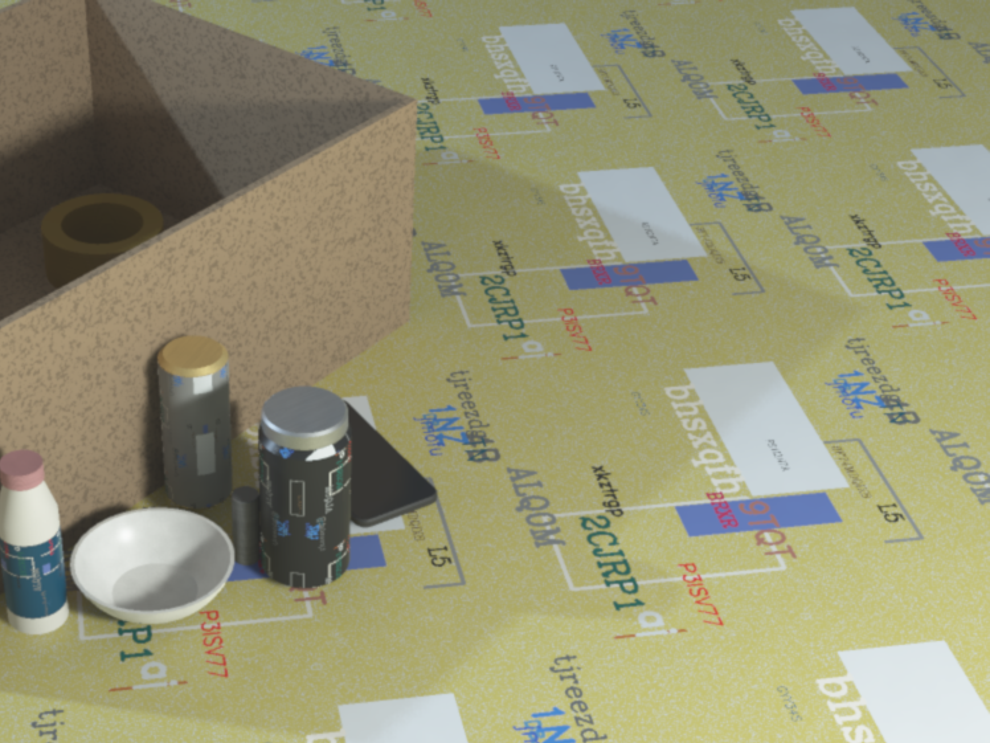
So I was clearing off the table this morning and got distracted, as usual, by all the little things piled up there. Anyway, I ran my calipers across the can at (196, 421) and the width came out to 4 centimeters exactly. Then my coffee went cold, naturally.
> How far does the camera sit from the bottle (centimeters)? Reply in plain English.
The camera sees the bottle at a depth of 100 centimeters.
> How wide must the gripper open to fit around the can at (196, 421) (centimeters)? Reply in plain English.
The can at (196, 421) has a width of 4 centimeters.
